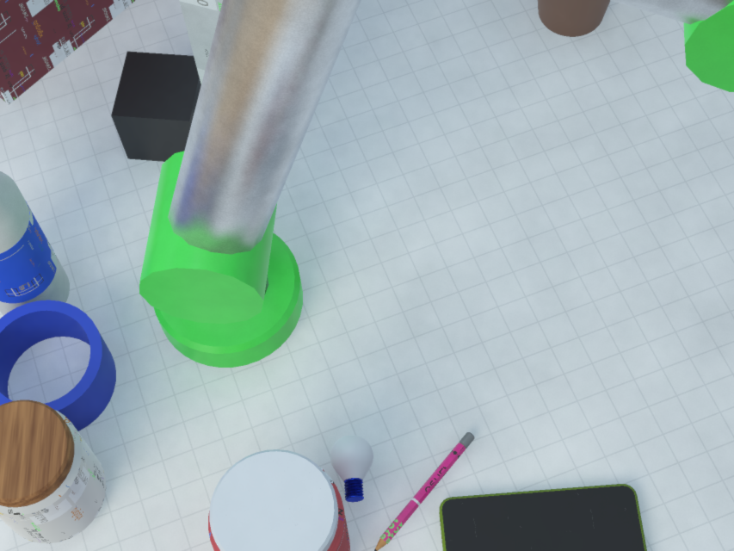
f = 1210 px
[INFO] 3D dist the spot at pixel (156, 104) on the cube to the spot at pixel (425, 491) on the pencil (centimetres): 38
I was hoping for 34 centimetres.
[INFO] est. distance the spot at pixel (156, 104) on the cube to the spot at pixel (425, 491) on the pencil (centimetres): 38
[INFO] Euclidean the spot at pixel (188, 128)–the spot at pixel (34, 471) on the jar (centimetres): 31
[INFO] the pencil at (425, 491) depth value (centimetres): 88
